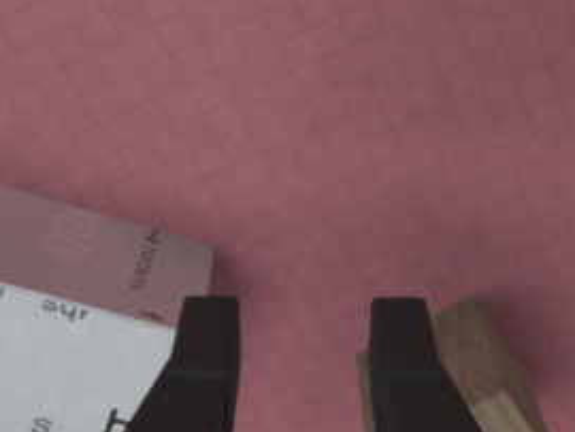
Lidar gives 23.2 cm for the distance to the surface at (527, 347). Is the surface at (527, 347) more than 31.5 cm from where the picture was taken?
no
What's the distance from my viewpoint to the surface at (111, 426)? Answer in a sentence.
The depth is 19.3 cm.
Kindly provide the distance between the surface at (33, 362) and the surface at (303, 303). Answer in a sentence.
I get 7.6 cm.
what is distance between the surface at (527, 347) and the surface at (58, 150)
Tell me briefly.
14.6 cm
